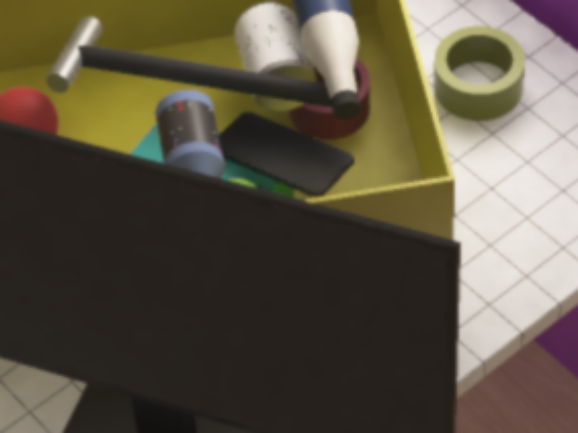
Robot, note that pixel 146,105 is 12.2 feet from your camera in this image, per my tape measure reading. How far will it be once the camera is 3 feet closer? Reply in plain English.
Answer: Going by the figure you gave, it's 9.2 feet.
